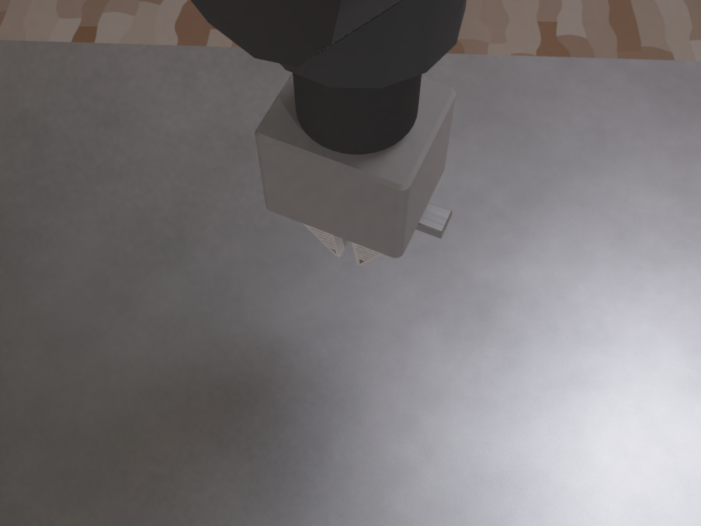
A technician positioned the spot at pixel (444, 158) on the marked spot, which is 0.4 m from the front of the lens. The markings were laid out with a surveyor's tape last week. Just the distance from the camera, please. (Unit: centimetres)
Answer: 40 centimetres, going by the figure you gave.
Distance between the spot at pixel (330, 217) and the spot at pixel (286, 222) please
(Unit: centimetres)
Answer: Straight line: 18.7 centimetres.
